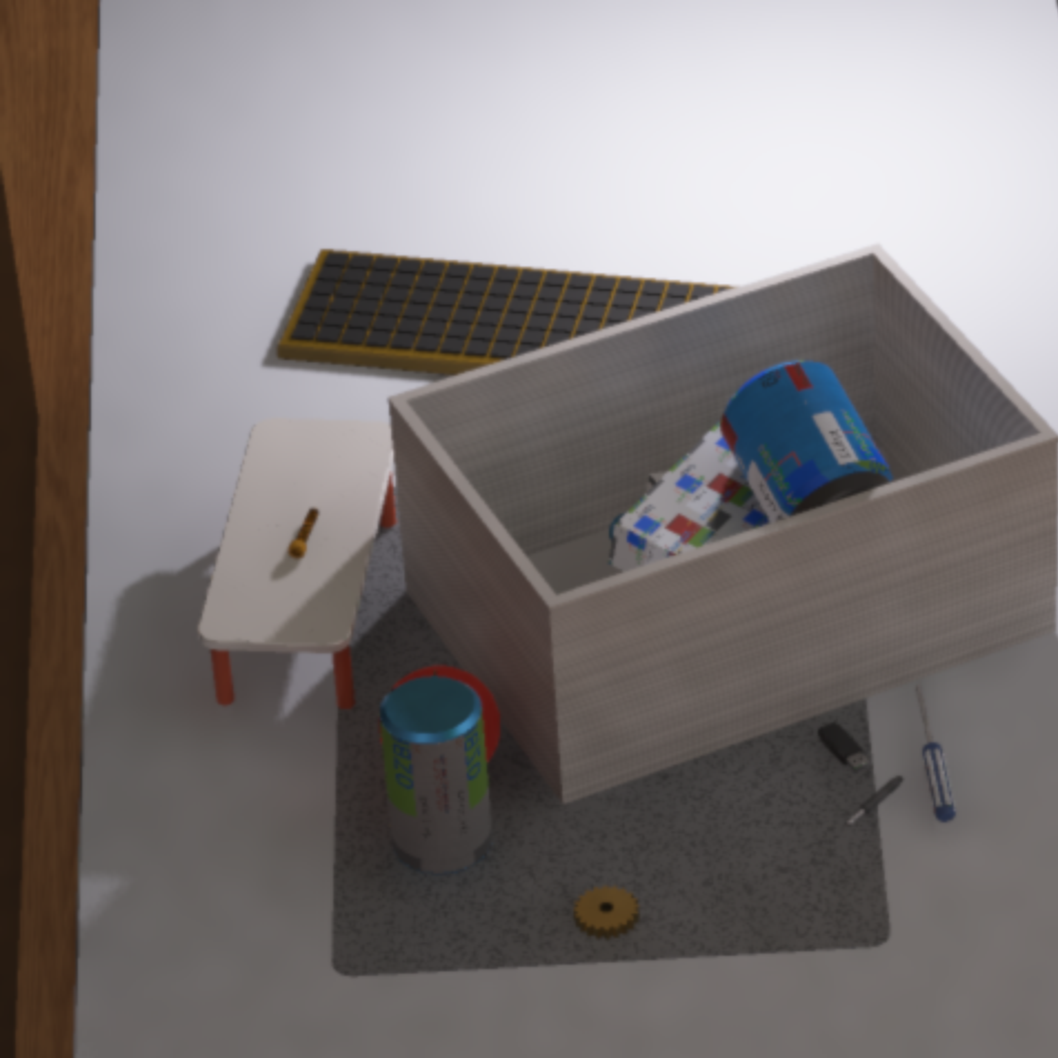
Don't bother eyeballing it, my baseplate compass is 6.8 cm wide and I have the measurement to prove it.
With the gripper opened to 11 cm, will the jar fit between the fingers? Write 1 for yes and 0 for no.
1
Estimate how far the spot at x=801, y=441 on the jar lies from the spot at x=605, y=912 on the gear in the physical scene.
34 cm
